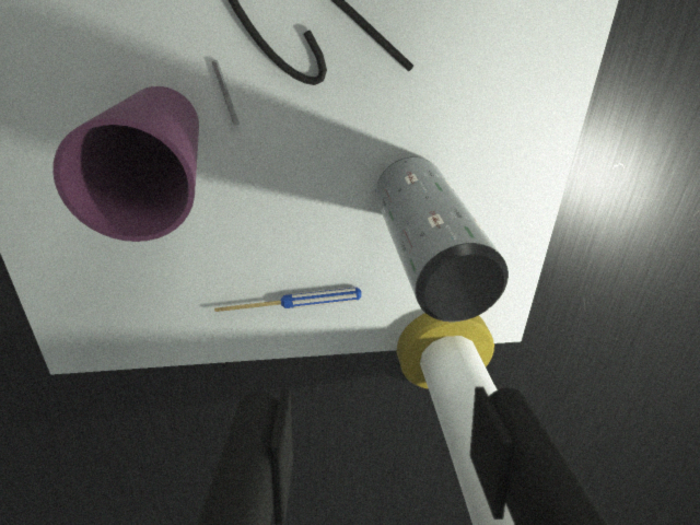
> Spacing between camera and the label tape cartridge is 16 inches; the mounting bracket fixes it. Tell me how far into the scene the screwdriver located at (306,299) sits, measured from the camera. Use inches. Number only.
16.4
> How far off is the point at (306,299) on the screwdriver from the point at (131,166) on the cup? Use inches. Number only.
6.7
